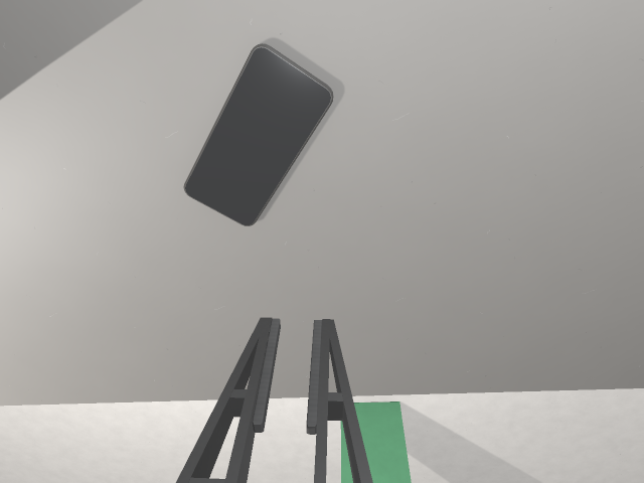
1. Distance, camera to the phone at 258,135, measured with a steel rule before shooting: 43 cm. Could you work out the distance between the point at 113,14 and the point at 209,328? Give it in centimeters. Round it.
39
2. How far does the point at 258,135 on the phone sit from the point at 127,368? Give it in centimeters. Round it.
44
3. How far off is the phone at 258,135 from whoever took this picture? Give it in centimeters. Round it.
43
